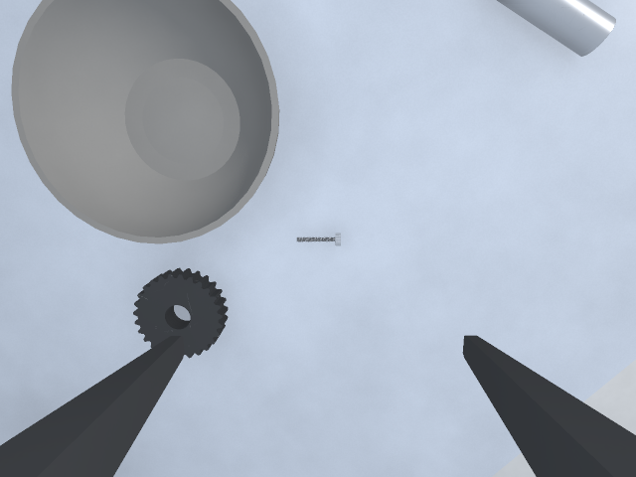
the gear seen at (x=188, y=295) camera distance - 8 inches
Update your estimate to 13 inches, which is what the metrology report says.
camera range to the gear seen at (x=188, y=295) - 13 inches
